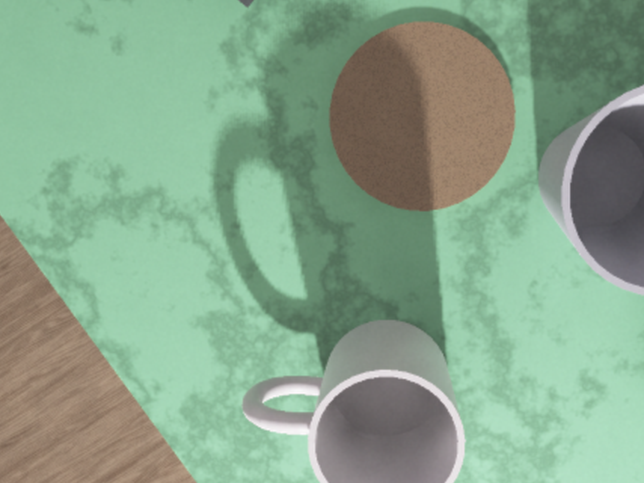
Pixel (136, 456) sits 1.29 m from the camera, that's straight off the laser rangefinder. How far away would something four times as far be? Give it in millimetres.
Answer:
5160 millimetres
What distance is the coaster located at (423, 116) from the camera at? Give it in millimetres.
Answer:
321 millimetres
